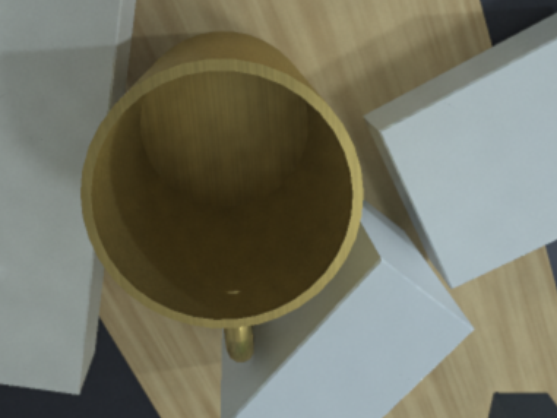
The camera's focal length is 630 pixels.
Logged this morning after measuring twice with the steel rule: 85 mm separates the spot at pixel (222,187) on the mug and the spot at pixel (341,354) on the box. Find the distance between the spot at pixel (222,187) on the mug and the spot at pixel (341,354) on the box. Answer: 85 mm.
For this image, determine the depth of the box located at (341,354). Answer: 173 mm.
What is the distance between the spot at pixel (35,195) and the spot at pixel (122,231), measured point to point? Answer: 53 mm.
